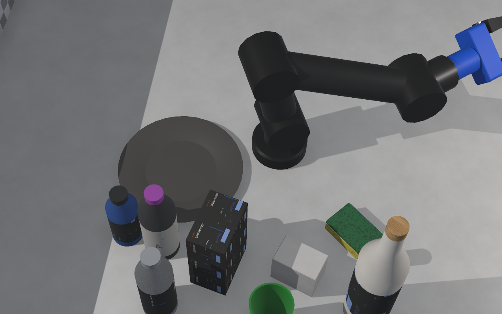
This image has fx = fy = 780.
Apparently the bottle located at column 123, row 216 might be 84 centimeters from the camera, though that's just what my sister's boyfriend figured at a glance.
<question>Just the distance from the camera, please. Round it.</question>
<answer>About 126 centimeters.</answer>
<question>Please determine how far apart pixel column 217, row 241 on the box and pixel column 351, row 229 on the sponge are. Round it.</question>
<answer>About 28 centimeters.</answer>
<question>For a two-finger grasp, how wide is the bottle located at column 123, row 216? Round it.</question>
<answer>About 5 centimeters.</answer>
